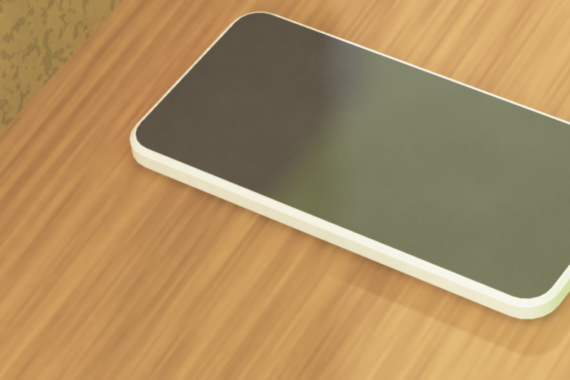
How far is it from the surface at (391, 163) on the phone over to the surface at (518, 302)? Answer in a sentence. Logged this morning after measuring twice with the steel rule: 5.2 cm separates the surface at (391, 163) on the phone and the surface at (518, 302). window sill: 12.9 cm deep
The surface at (391, 163) on the phone and the surface at (518, 302) are 5.2 cm apart.
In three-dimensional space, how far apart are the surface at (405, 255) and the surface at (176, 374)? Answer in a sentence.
The distance from the surface at (405, 255) to the surface at (176, 374) is 5.7 cm.
